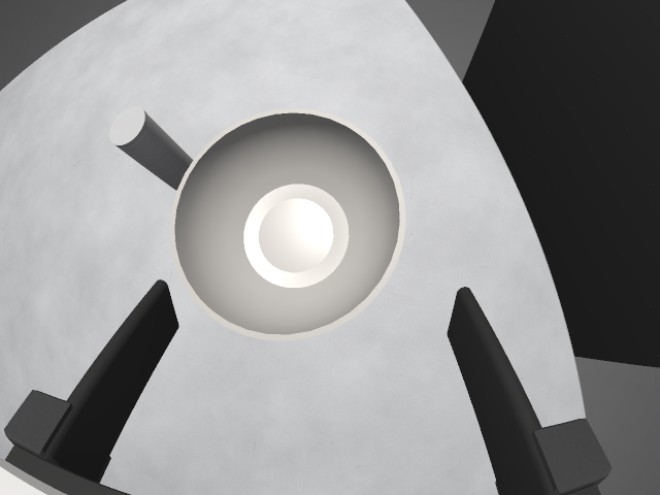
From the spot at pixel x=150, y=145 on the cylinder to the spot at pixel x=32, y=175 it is 0.21 metres.
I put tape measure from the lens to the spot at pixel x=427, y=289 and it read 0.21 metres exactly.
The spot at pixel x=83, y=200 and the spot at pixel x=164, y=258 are 0.11 metres apart.
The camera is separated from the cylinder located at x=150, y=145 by 0.17 metres.
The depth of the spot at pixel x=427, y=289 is 0.21 metres.
